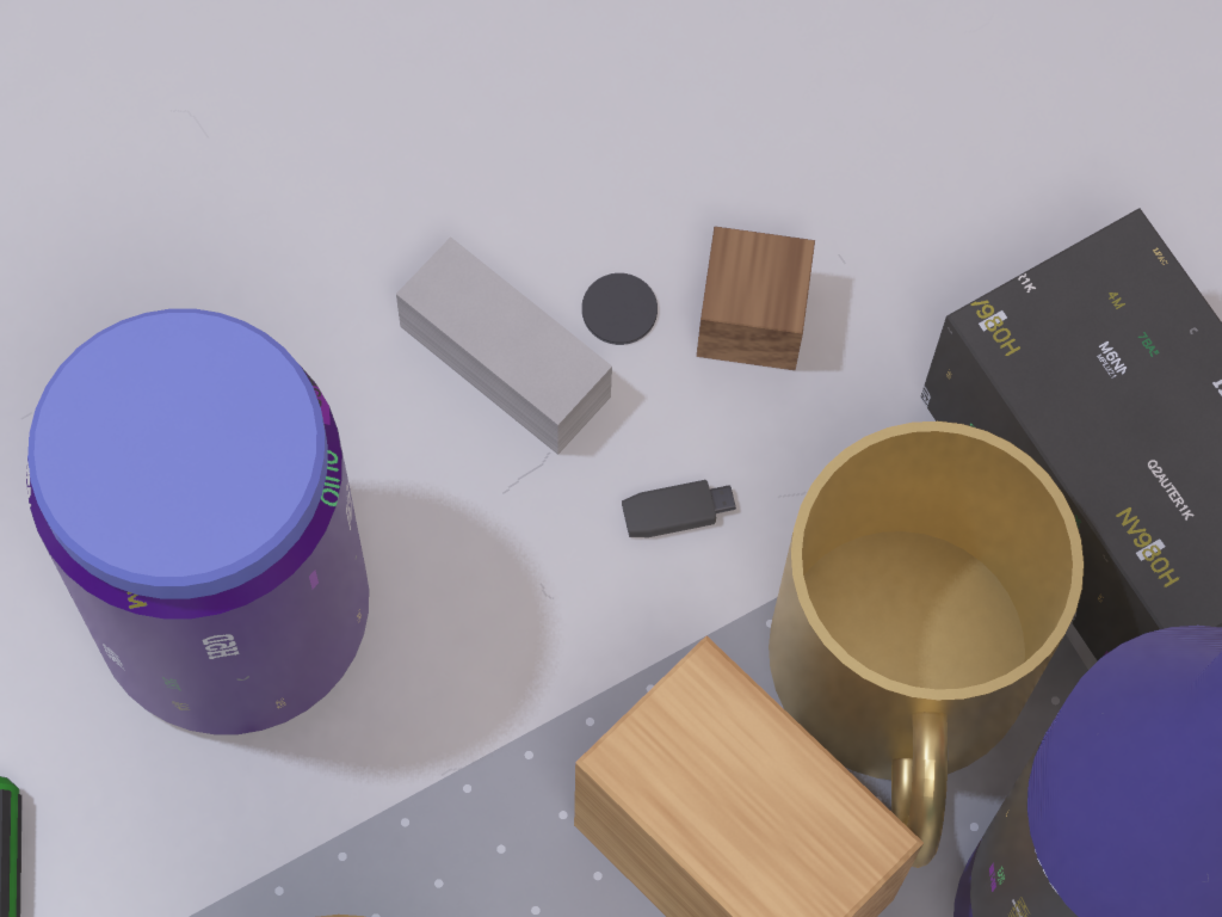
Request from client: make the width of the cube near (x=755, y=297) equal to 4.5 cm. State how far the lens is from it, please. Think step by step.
Physical size ≈ 3.2 cm
Endpoints: (704, 291), (806, 305)
Size in the image = √((806 − 704)² + (305 − 291)²) = 103 px
Focal length ≈ 2980 px
Distance = focal length × physical size / size in the image = 2980 × 3.2 / 103 = 92.6 cm
